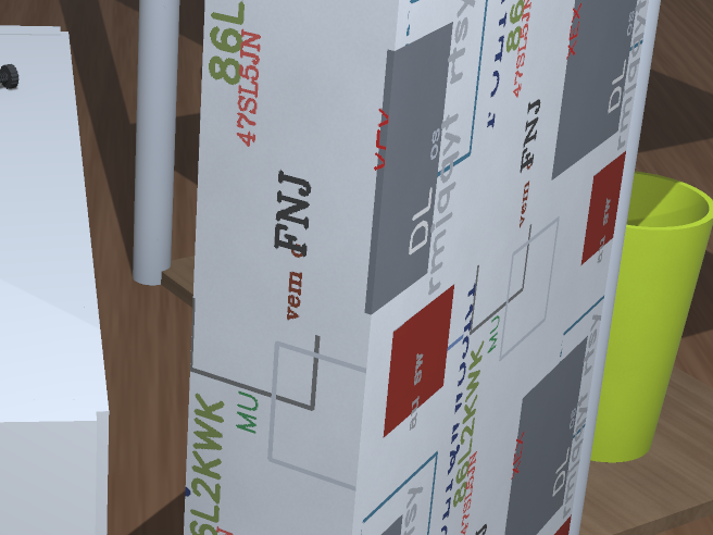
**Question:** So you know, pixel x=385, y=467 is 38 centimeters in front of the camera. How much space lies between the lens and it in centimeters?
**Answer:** 38 centimeters.

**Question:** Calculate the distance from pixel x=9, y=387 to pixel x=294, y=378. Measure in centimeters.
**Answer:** ~5.9 centimeters.

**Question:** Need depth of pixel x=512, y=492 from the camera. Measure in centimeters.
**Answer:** ~46.5 centimeters.

